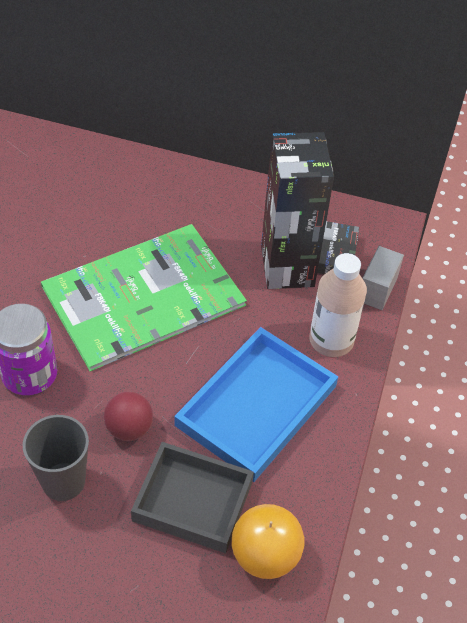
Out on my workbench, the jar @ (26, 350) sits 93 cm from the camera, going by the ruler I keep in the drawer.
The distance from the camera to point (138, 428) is 93.5 cm.
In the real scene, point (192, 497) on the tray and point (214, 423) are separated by 8.6 cm, point to point.
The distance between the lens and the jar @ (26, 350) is 93 cm.
